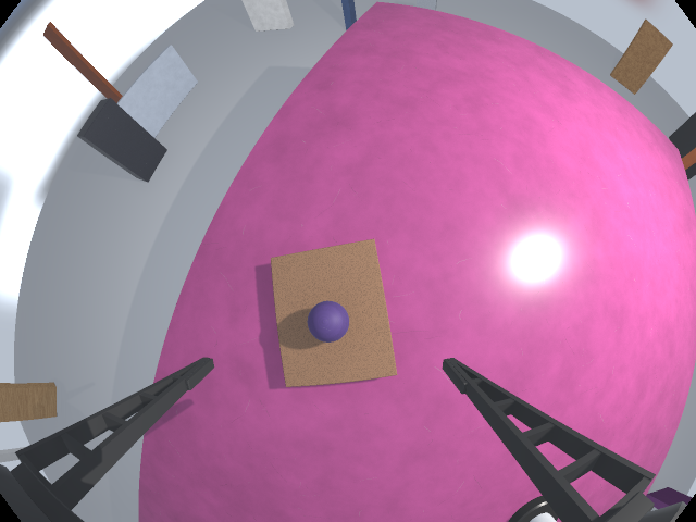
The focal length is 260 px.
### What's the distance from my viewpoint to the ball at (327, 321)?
Approx. 22.3 centimeters

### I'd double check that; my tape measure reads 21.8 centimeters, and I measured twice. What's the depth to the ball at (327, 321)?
21.8 centimeters

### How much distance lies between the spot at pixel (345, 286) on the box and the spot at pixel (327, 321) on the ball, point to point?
Approx. 5.3 centimeters

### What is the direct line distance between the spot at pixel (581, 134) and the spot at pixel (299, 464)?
Approx. 67.2 centimeters

